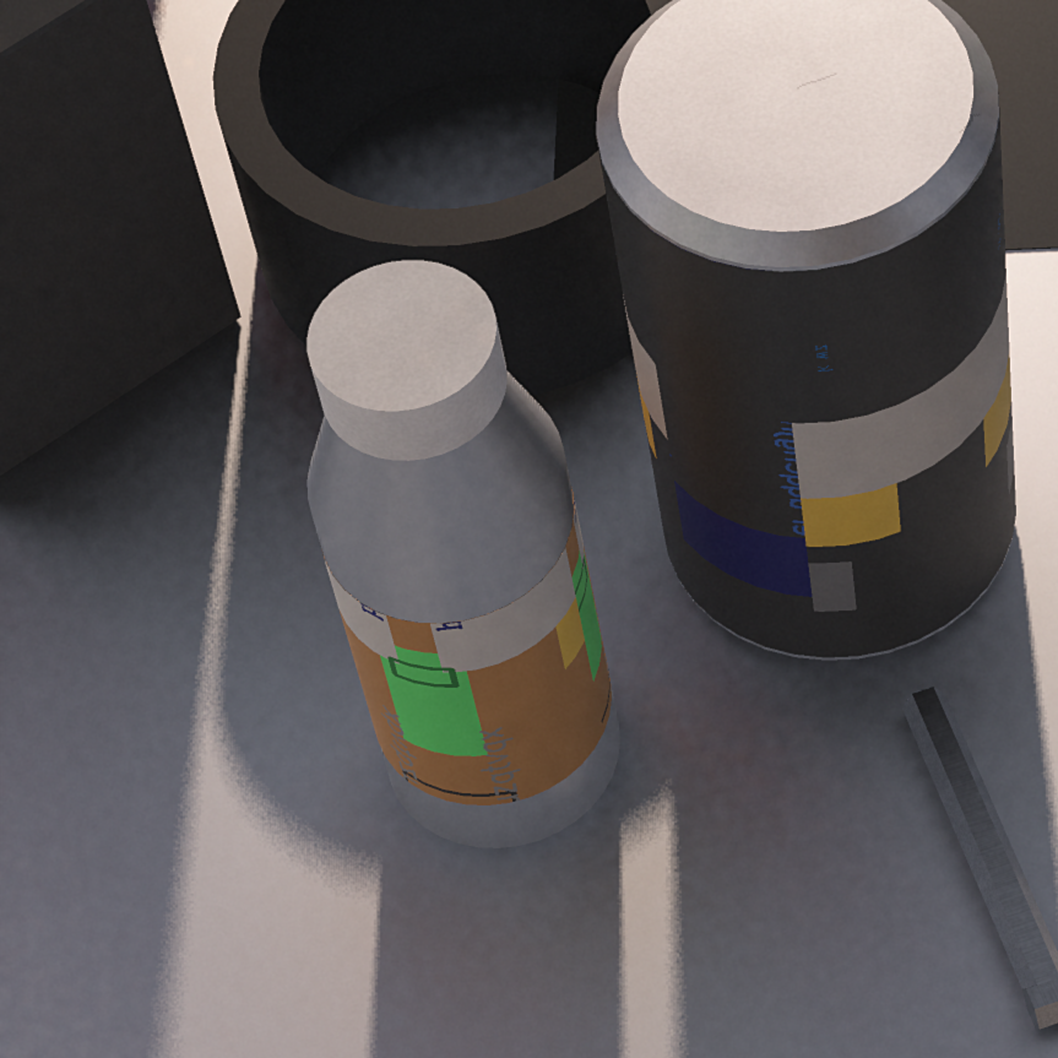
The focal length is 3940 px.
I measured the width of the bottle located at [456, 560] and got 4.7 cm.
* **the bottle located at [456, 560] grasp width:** 4.7 cm
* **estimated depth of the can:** 70.6 cm
